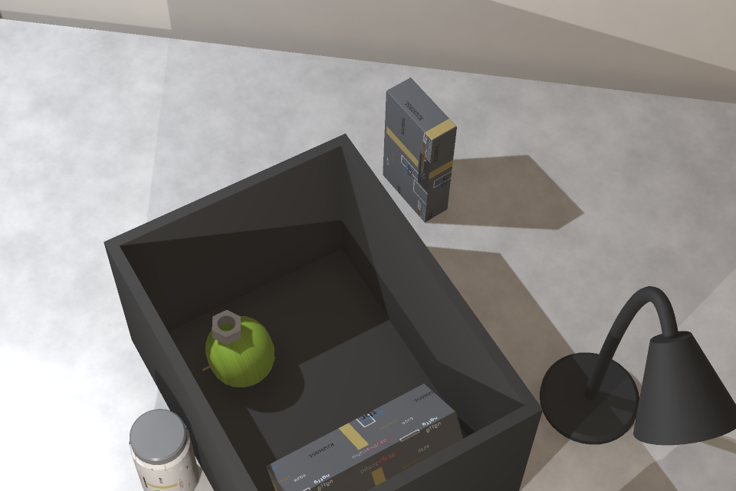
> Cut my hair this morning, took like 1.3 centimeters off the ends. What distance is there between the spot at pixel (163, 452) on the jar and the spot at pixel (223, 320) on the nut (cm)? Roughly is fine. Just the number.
19
